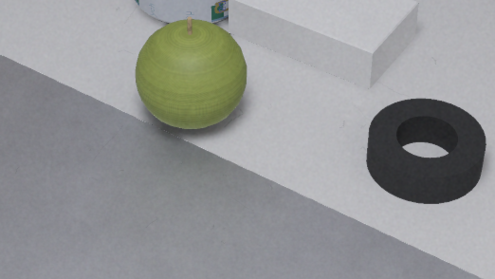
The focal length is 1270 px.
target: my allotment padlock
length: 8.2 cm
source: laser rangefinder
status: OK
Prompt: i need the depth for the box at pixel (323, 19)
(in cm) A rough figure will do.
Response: I'd say 72 cm.

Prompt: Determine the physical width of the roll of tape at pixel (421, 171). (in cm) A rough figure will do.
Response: 6 cm or so.

